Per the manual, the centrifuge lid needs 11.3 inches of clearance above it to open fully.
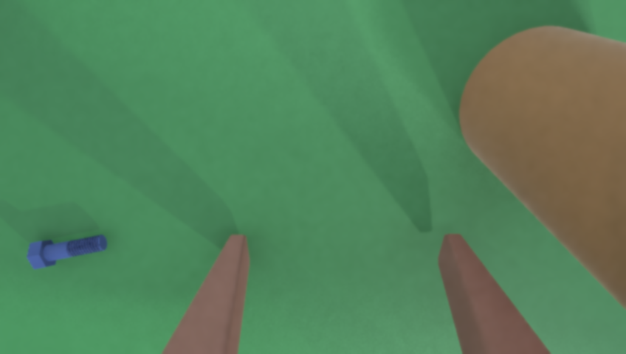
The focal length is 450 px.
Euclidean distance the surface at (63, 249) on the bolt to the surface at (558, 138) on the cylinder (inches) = 5.2
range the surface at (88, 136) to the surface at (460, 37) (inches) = 4.1
